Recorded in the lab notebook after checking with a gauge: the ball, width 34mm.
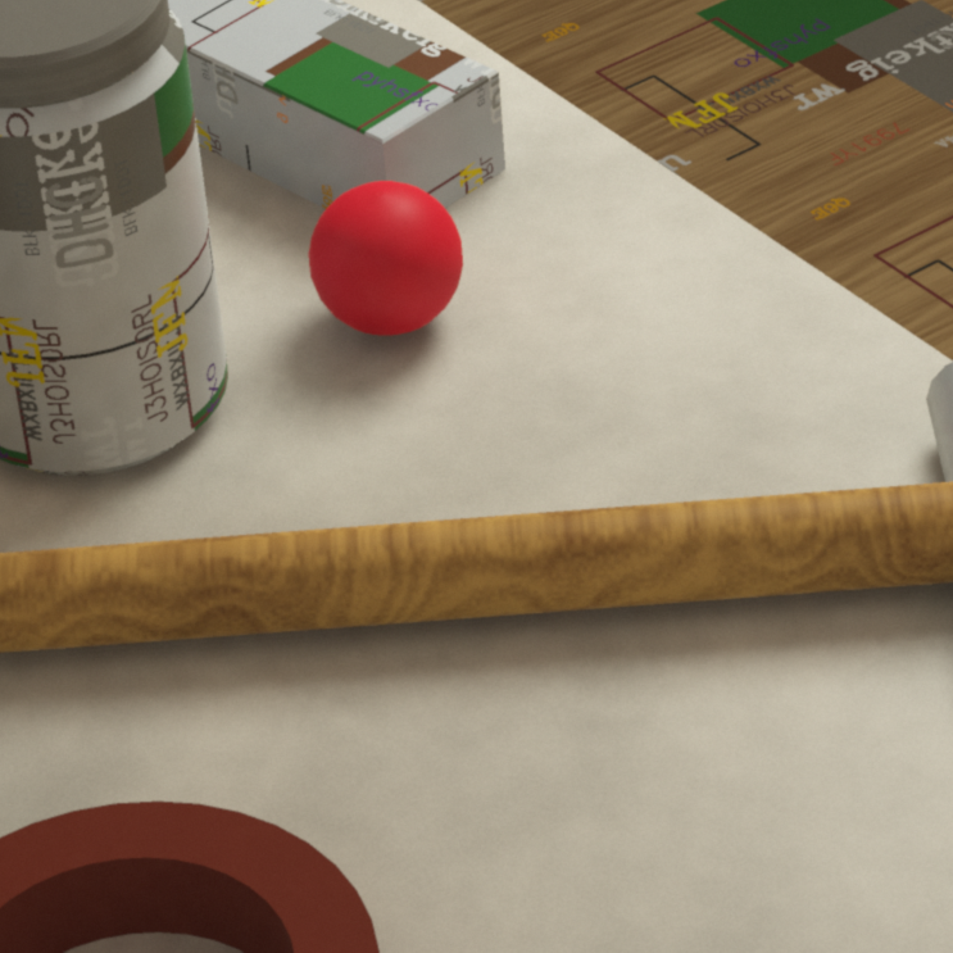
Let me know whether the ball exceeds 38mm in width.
no

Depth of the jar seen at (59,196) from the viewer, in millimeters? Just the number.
741

